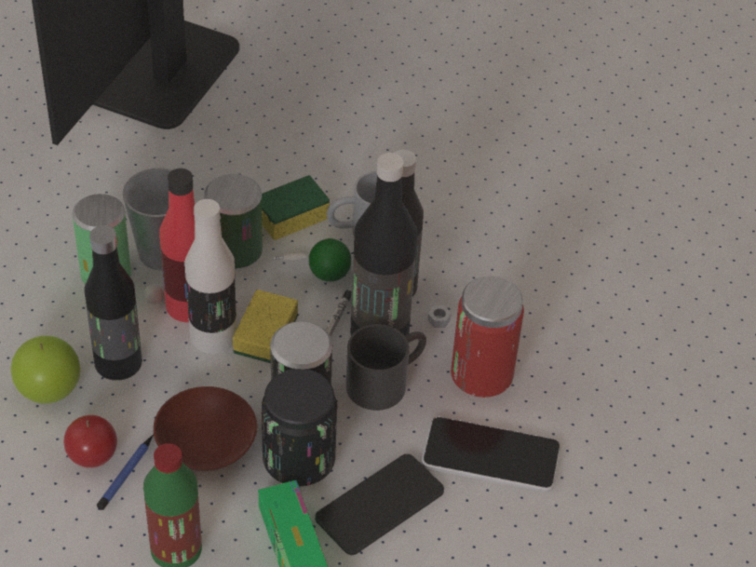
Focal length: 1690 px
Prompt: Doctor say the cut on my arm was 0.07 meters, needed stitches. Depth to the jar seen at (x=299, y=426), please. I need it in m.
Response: 1.91 meters

